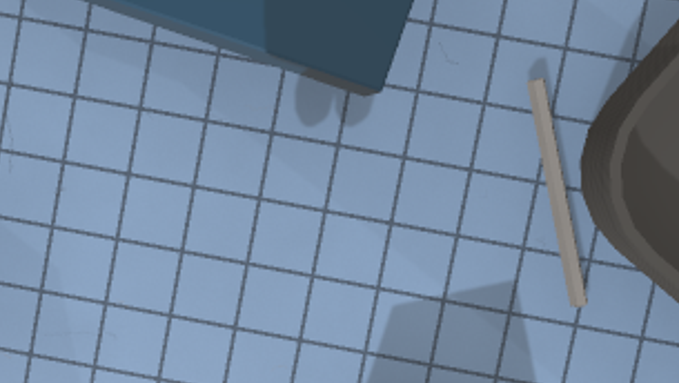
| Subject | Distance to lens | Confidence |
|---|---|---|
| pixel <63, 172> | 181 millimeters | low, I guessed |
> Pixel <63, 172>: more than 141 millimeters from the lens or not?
Yes.
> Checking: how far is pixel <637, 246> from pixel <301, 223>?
88 millimeters.
